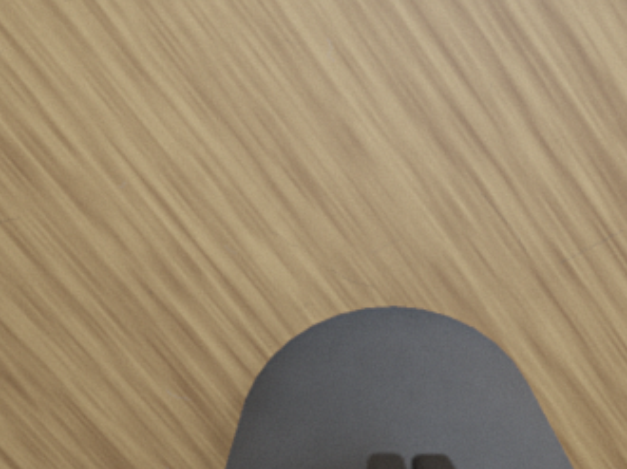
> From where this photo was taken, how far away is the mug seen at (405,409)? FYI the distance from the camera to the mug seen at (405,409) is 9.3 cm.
9.3 cm
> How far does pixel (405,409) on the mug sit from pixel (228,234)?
roughly 5 cm
